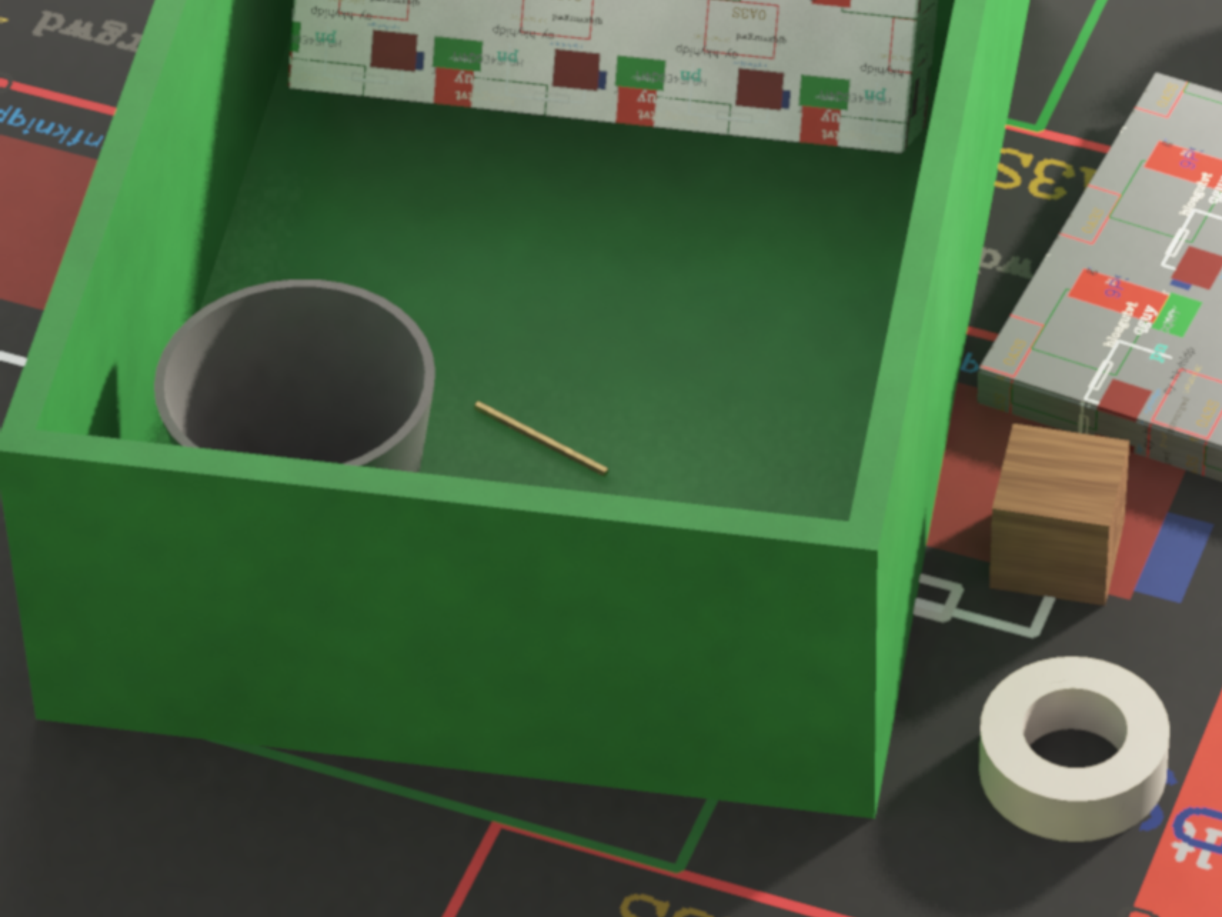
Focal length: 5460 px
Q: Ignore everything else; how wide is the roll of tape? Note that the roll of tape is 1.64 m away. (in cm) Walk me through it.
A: Distance from the camera ≈ 164.0 cm (as stated)
Opposite edges: (981, 749), (1167, 749)
Size in pixels = 1167 − 981 = 186 px
Real size = distance from the camera × size in pixels ÷ focal length = 164.0 × 186 ÷ 5460 = 5.6 cm
